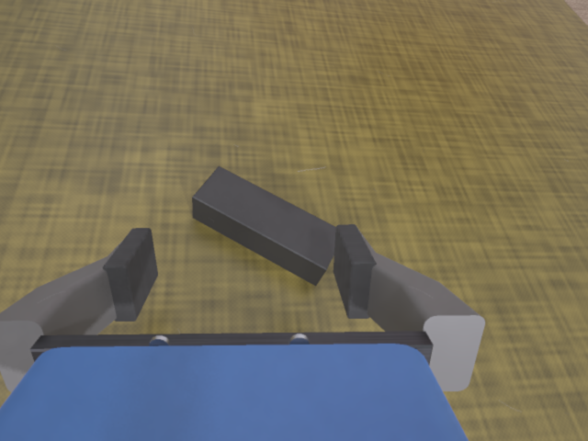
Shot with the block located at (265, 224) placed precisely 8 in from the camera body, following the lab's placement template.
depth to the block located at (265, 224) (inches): 8
